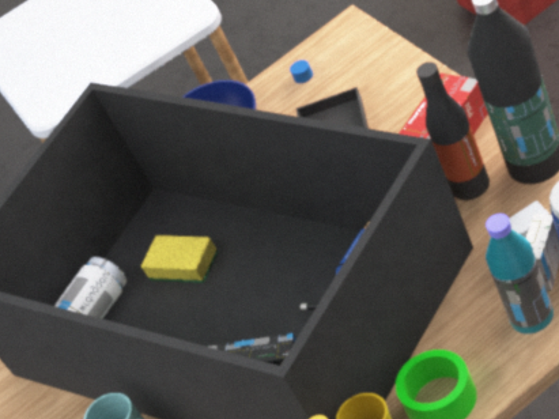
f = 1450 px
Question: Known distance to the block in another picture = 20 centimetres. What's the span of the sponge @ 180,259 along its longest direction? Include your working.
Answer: Distance: about 218.9 cm
Edges: (146, 258), (214, 260)
Apparent size = sqrt((214 - 146)^2 + (260 - 258)^2) = 68 px
Actual size = distance * apparent size / focal length = 218.9 * 68 / 1450 = 10.3 cm
